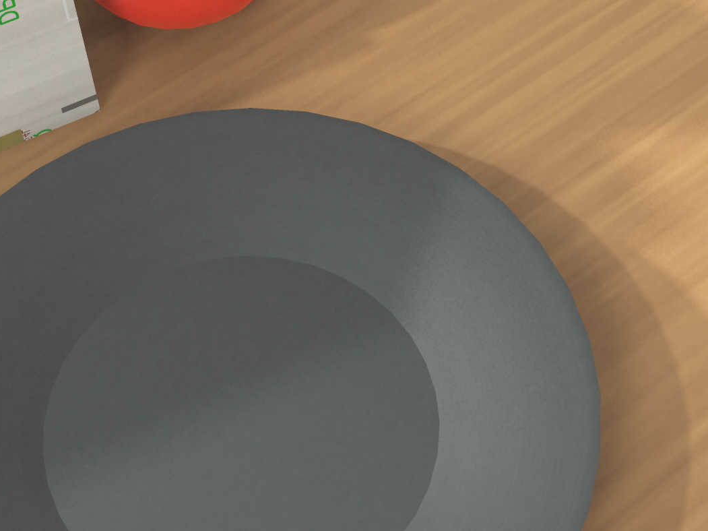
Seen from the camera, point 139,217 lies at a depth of 393 millimetres.
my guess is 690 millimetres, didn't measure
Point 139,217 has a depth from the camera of 393 millimetres.
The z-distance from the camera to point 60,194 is 389 millimetres.
